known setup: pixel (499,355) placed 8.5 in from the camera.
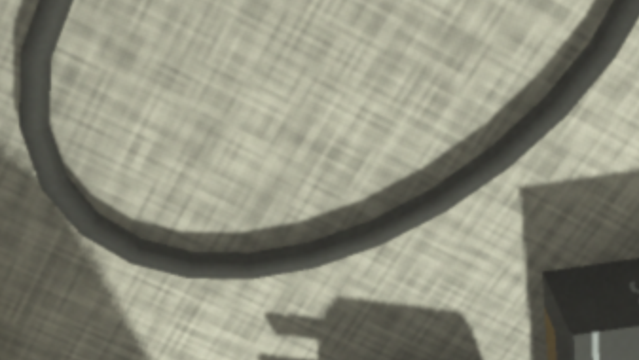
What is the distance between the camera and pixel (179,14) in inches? 6.9 in.
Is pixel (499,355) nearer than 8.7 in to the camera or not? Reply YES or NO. YES.
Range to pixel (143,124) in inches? 7.4 in.
